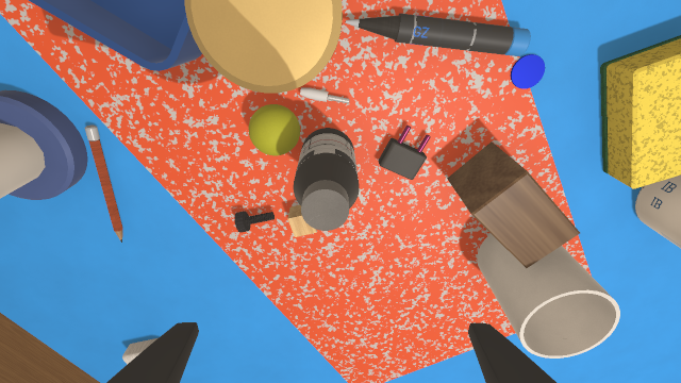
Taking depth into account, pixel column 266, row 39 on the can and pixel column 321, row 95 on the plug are 12.5 cm apart.
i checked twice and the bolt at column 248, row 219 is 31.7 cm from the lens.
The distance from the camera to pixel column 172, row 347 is 11.1 cm.
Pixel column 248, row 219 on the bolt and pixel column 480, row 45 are 23.7 cm apart.
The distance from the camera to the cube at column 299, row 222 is 30.9 cm.
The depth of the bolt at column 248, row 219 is 31.7 cm.
